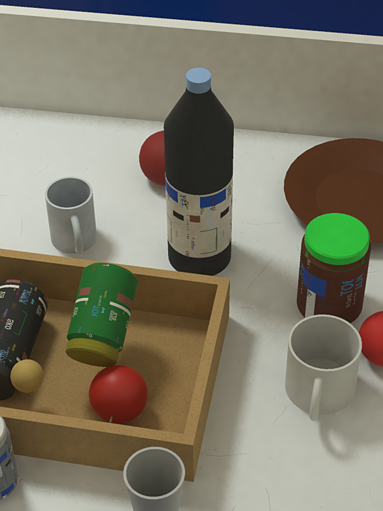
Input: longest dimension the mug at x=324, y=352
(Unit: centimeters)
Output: 12 cm
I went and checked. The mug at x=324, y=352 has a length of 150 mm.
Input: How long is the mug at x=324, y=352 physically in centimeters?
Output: 15 cm
